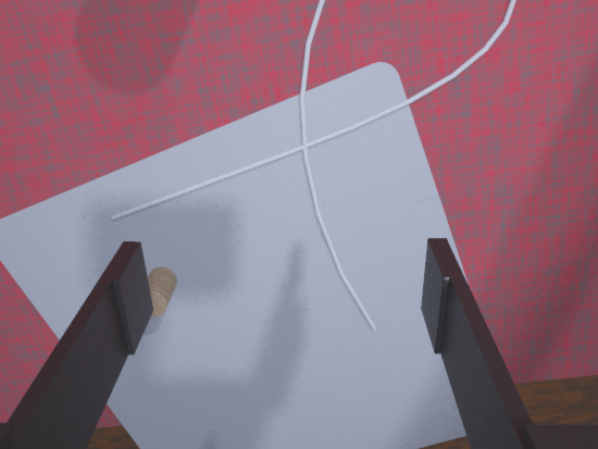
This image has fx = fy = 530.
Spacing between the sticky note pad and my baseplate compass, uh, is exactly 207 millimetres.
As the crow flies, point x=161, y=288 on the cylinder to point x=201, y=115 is 127 millimetres.
